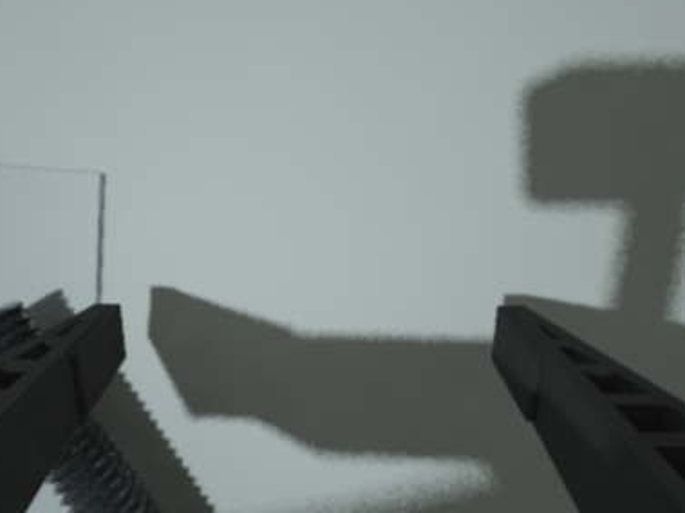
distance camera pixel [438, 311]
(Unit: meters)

About 0.161 m

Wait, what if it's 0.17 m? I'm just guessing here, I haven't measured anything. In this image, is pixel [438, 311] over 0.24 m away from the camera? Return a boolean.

False

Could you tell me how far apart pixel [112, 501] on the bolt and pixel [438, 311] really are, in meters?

About 0.094 m

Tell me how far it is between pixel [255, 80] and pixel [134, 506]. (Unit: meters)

About 0.114 m

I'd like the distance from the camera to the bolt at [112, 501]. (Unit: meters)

About 0.144 m

